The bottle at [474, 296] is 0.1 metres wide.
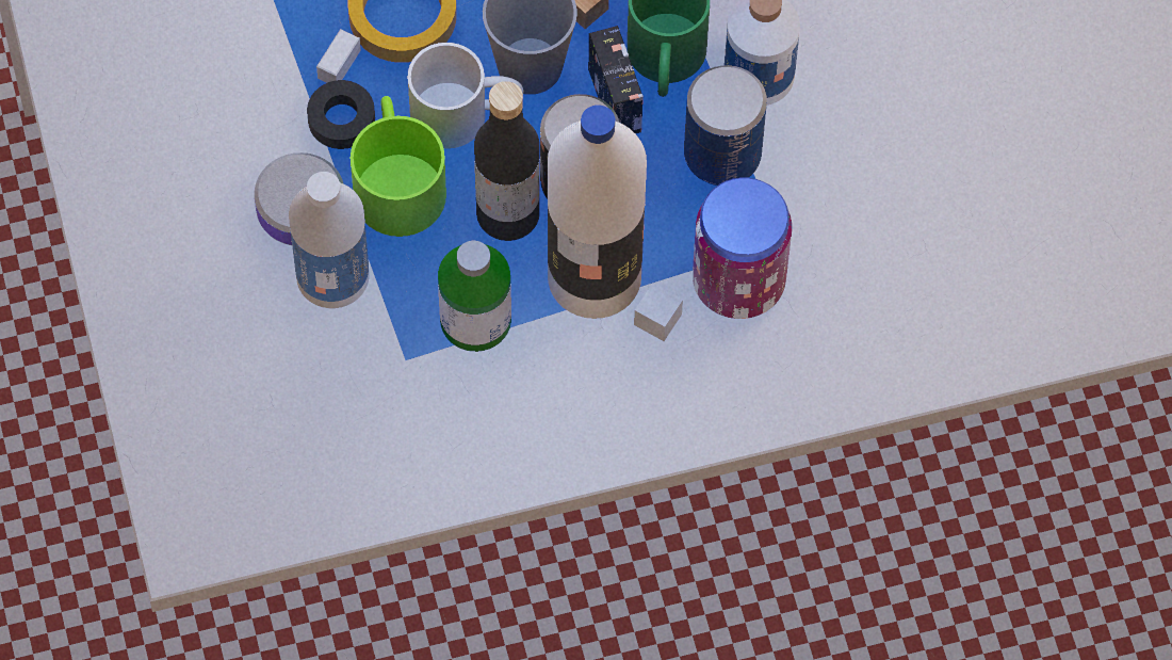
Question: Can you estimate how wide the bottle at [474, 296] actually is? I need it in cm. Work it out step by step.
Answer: Actual size = 10.0 cm (as stated)
No estimate is needed, so the answer is 10.0 cm.
